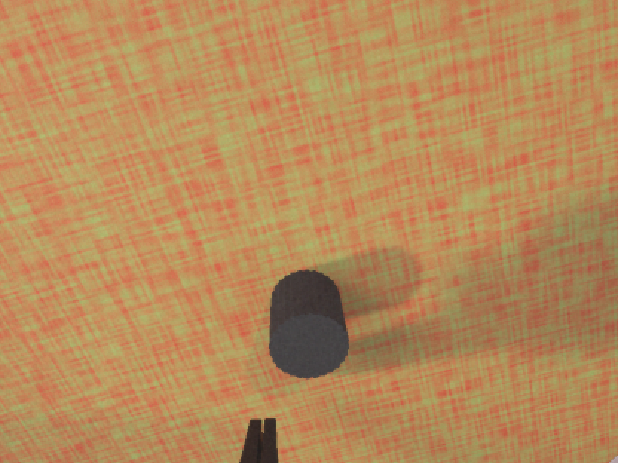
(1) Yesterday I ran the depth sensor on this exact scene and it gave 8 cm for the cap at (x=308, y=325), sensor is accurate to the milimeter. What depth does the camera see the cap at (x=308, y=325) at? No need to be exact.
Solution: The depth is 8 cm.
